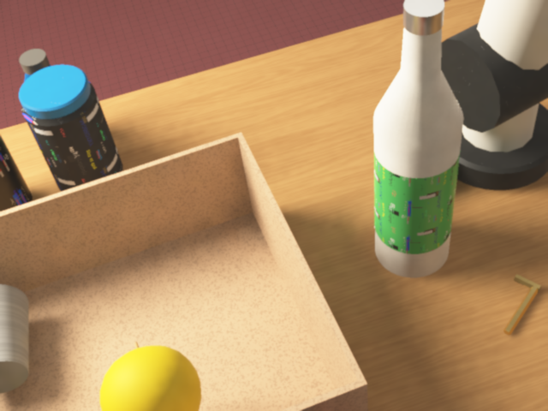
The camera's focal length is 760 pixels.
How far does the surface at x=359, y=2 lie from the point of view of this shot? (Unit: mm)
2128 millimeters.
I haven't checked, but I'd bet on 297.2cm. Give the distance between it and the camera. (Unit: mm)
2128 millimeters.
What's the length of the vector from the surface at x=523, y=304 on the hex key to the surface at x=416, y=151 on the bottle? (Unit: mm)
208 millimeters.
